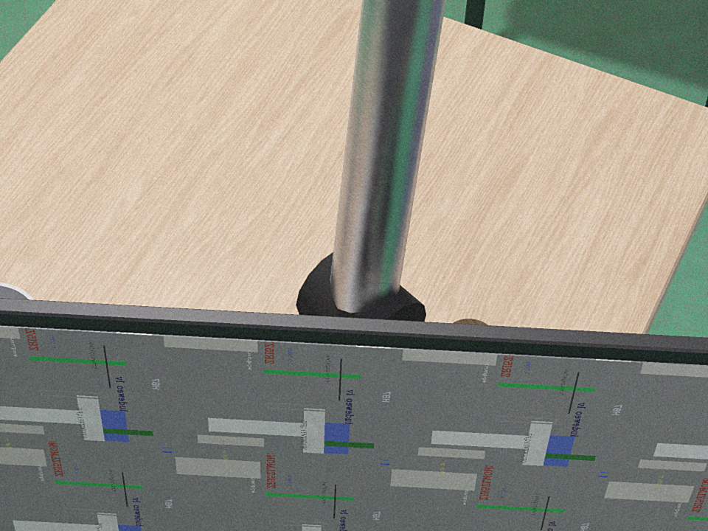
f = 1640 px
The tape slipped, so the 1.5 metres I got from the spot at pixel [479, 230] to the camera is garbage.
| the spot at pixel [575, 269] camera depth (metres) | 1.33 |
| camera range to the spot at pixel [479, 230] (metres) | 1.35 |
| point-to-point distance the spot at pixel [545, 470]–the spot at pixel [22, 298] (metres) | 0.58 |
